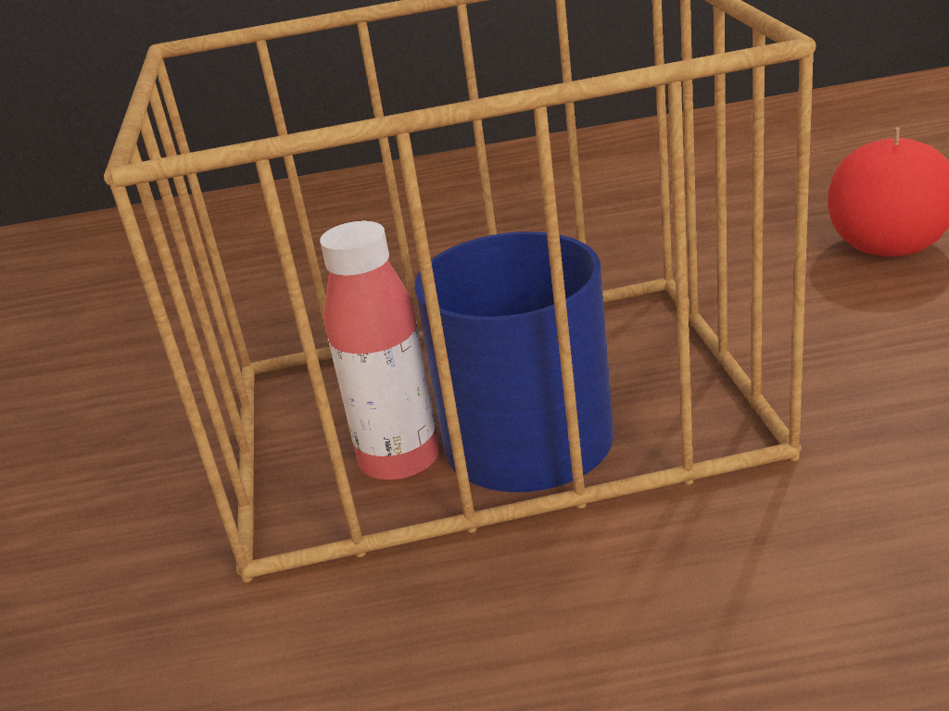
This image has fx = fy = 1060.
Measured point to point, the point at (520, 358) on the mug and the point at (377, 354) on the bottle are 7 centimetres apart.
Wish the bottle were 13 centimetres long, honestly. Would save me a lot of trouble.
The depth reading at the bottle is 49.6 centimetres.
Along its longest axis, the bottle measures 13.2 centimetres.
